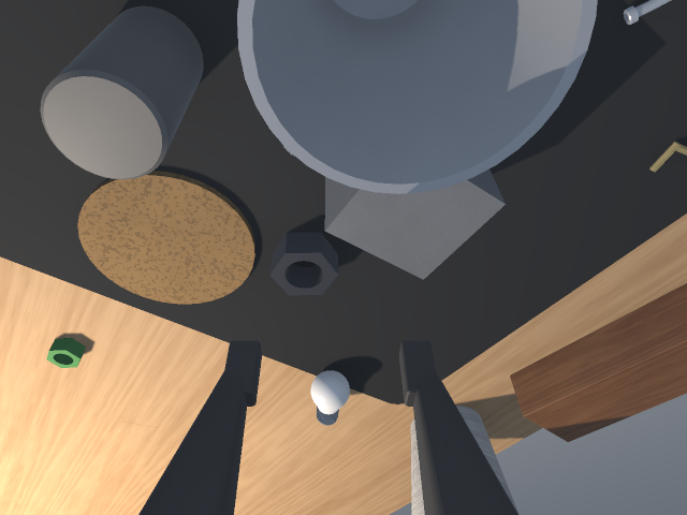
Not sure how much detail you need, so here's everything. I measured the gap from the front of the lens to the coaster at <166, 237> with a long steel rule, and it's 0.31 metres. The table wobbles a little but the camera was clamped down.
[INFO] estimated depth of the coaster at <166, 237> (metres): 0.31
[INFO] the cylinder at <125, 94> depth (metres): 0.17
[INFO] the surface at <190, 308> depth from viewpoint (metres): 0.36
